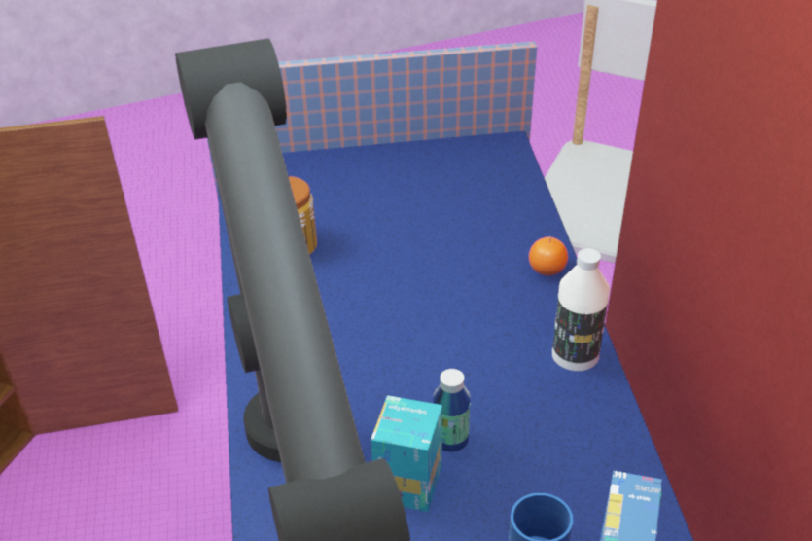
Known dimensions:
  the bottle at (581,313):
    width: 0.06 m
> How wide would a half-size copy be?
0.03 m
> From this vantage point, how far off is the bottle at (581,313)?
1.33 m
